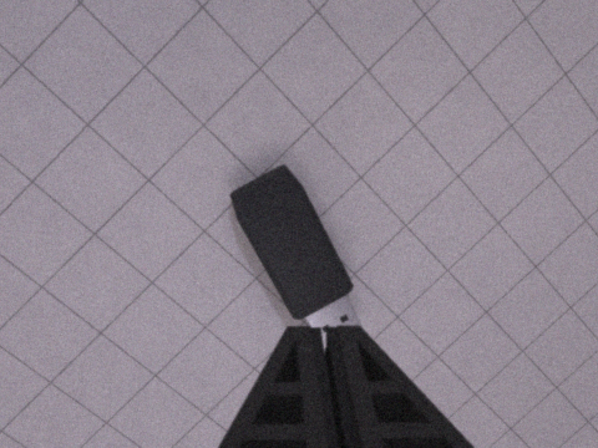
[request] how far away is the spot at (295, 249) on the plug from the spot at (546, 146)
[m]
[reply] 0.072 m
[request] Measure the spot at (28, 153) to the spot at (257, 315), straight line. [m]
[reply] 0.069 m
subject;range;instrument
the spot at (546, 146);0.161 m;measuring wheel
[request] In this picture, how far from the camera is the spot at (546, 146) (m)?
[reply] 0.161 m
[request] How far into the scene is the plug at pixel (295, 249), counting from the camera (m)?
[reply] 0.148 m
